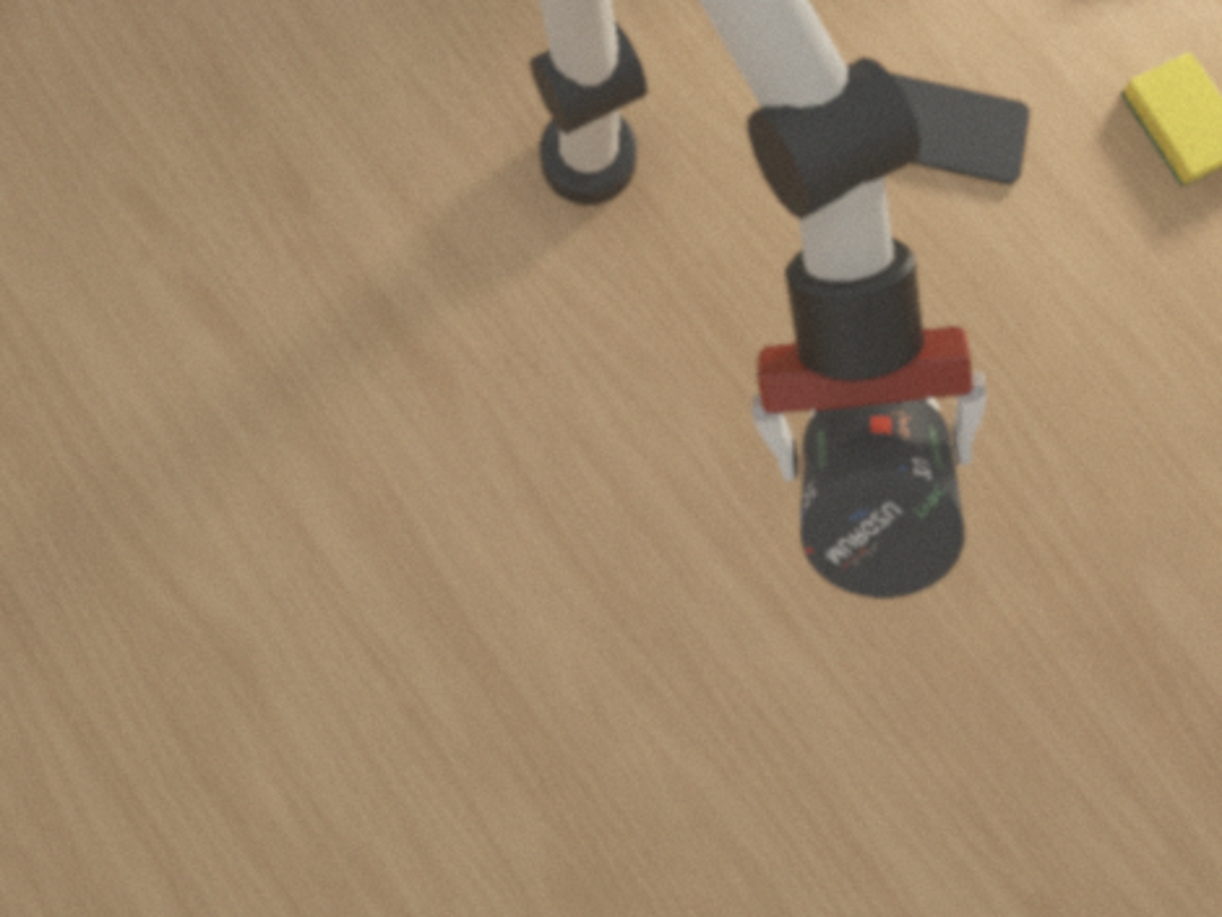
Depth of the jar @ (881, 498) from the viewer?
About 0.747 m from the camera.
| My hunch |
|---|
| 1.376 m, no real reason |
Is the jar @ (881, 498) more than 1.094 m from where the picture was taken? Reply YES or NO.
NO.
